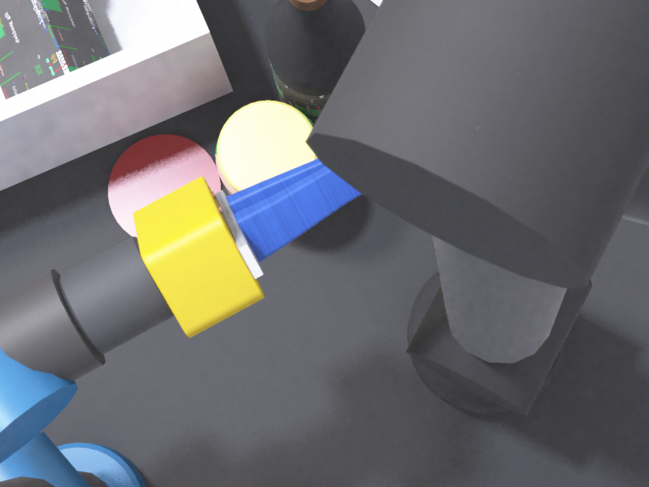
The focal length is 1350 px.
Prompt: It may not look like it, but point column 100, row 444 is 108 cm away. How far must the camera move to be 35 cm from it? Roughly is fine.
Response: 73 cm.

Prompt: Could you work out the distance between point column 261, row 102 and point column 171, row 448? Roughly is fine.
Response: 29 cm.

